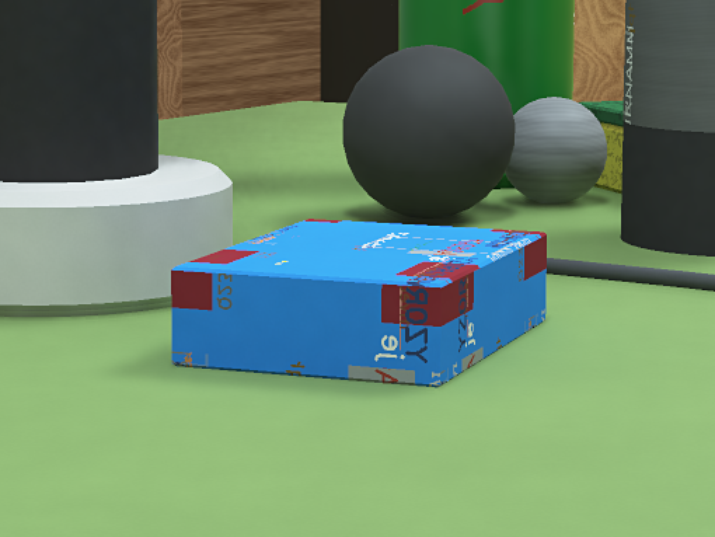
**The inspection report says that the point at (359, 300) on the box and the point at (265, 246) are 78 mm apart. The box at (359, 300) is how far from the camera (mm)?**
It's 765 mm away.

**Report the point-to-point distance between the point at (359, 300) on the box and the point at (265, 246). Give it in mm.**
78 mm, as you mentioned.

